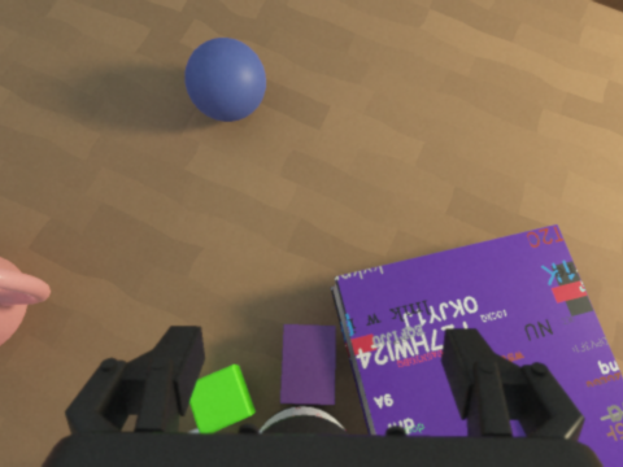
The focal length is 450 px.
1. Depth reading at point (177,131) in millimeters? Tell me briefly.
342 mm.
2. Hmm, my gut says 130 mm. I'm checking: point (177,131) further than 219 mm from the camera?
Yes
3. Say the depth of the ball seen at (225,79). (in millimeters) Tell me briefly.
297 mm.
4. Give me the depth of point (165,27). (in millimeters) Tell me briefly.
370 mm from the camera.
